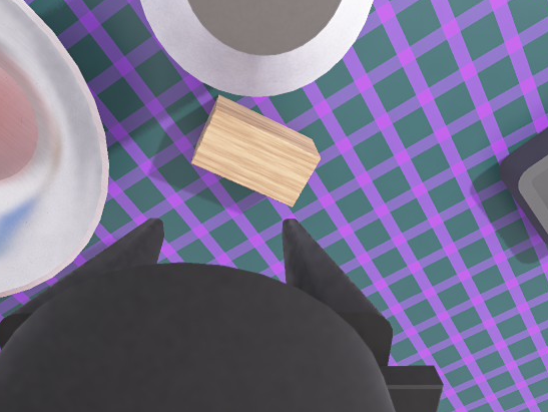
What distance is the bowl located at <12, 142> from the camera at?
0.23m
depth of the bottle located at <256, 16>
0.08m
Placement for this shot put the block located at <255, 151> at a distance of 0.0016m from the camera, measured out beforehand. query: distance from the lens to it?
I think there's been a mix-up: it looks like 0.21m, not 0.0016m.
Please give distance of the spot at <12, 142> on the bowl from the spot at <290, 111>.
0.15m
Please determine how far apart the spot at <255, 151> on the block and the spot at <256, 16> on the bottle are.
0.13m
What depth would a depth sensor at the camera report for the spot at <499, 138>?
0.25m
